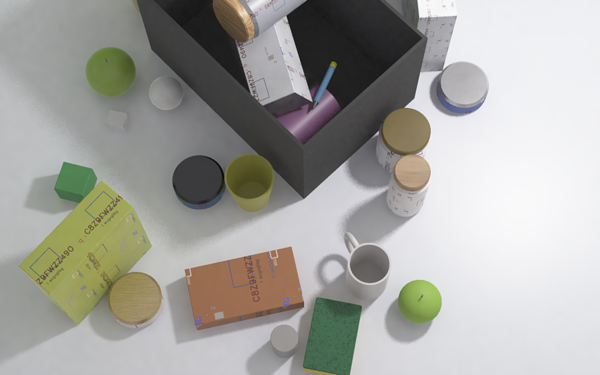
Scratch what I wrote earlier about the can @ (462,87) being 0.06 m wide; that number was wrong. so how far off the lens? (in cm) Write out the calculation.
Real size ≈ 8.4 cm
Edge pixels: (438, 81), (487, 93)
Size in pixels = √((487 − 438)² + (93 − 81)²) = 50 px
Focal length ≈ 1090 px
Depth = focal length × real size / size in pixels = 1090 × 8.4 / 50 = 183.1 cm
